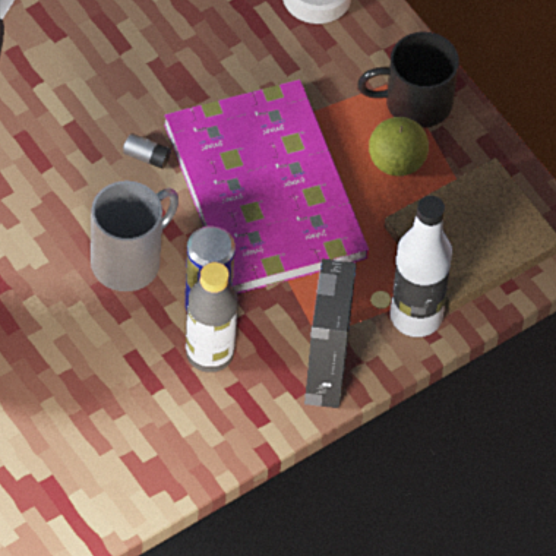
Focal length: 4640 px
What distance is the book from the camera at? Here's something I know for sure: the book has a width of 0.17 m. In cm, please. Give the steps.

Physical size = 17.0 cm (from the question)
Edges: (198, 213), (331, 160)
Apparent size = sqrt((331 - 198)^2 + (213 - 160)^2) = 143 px
Depth = focal length * physical size / apparent size = 4640 * 17.0 / 143 = 551.6 cm
